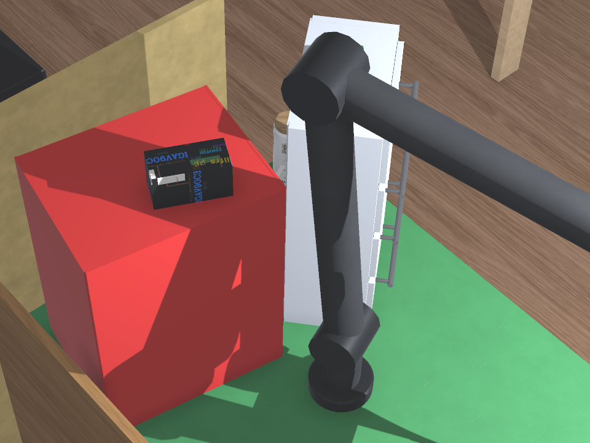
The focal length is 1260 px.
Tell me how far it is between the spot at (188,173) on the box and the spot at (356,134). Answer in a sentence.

The Euclidean distance from the spot at (188,173) on the box to the spot at (356,134) measures 0.29 m.

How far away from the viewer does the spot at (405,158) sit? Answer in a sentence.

The camera sees the spot at (405,158) at a depth of 2.31 m.

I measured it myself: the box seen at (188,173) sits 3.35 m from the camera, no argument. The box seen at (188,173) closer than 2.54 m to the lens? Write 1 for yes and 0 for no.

0

